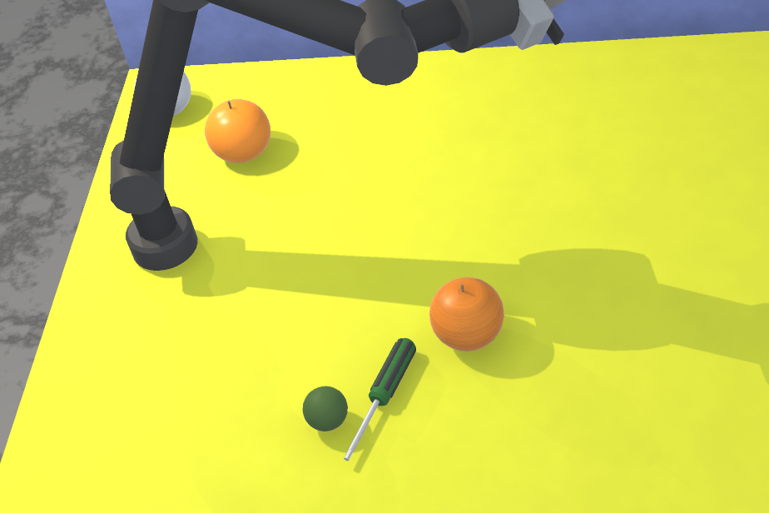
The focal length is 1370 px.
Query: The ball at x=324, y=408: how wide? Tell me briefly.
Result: My estimate is 0.04 m.
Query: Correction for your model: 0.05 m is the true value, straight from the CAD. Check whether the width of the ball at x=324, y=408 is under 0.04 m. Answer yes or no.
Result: No
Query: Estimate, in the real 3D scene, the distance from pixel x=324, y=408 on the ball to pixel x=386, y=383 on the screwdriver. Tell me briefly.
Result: 0.08 m
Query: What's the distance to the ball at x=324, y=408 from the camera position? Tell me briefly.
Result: It's 1.56 m away.
